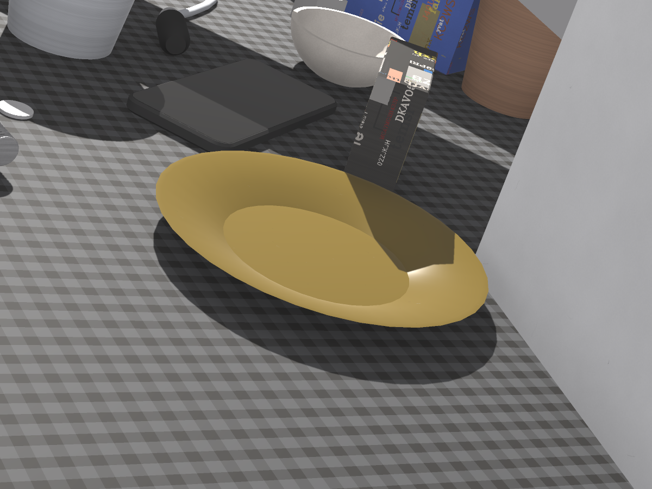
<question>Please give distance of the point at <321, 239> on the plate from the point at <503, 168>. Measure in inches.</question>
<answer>8.7 inches.</answer>
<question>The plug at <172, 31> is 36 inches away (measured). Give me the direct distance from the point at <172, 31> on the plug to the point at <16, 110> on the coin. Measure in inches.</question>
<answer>6.5 inches.</answer>
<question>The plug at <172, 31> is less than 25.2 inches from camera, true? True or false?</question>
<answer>False.</answer>
